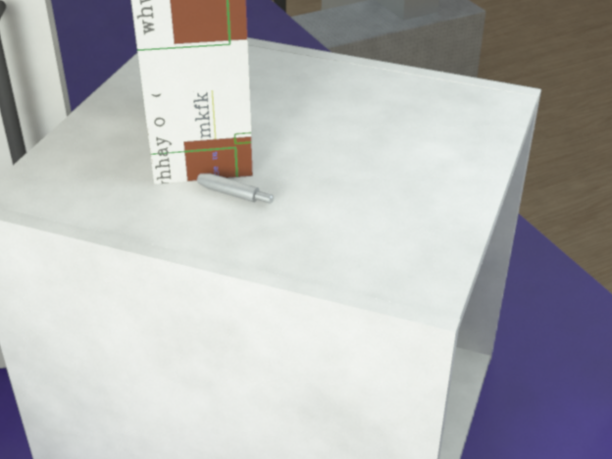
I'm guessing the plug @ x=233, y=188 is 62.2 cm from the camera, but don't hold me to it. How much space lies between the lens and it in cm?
About 55.2 cm.
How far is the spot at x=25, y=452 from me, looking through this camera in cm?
About 73.9 cm.
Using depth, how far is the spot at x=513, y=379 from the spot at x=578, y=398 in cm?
About 5.6 cm.
